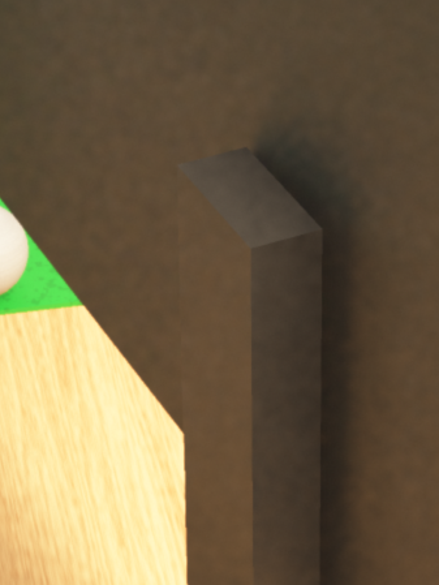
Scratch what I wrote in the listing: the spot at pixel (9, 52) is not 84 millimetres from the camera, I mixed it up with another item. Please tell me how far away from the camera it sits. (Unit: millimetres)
1241

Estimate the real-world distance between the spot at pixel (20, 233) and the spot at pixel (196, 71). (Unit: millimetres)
389

